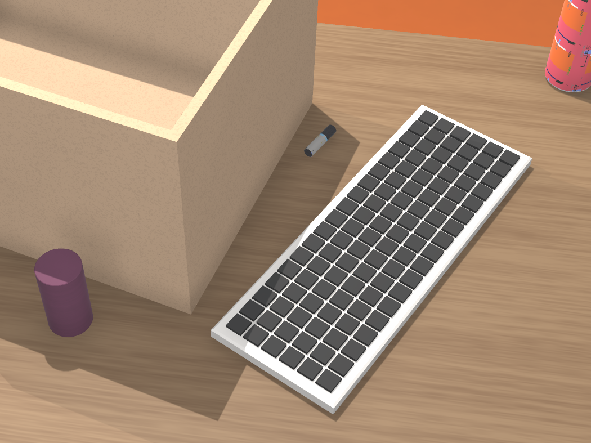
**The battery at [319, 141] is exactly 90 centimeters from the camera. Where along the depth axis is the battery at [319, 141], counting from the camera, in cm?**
90 cm.

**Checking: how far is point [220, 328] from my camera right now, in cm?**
That's 76.6 cm.

